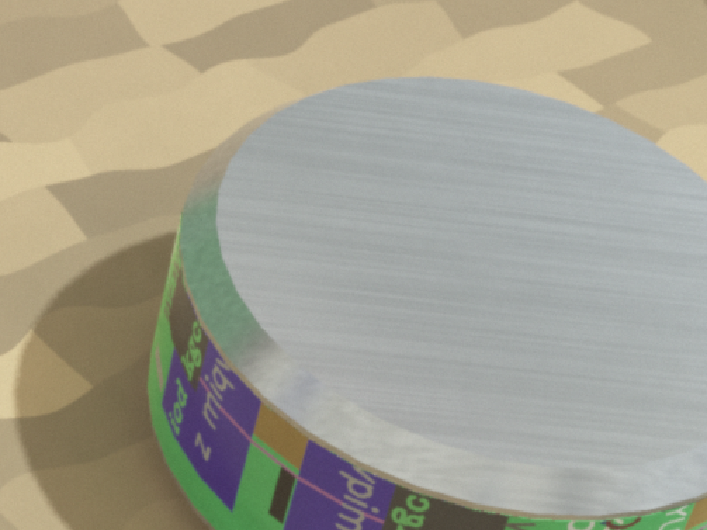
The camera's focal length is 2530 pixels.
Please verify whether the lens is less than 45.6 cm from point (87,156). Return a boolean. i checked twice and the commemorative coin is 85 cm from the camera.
true
